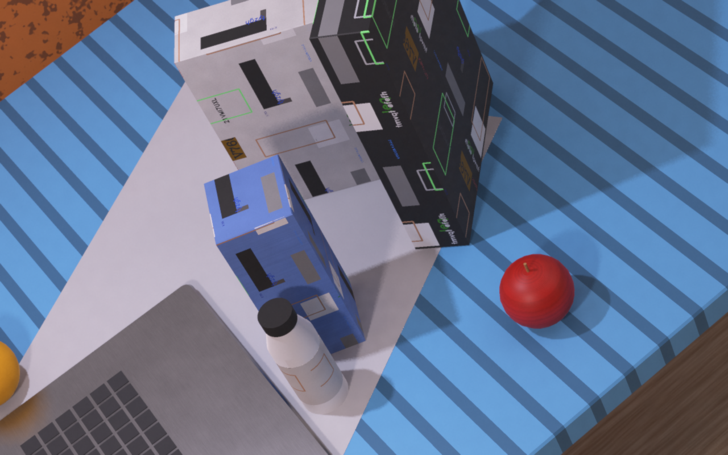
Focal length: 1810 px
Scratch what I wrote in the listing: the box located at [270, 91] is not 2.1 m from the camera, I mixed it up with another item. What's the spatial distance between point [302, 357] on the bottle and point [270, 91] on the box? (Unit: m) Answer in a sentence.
Taking depth into account, point [302, 357] on the bottle and point [270, 91] on the box are 0.25 m apart.
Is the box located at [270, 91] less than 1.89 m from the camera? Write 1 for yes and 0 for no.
1
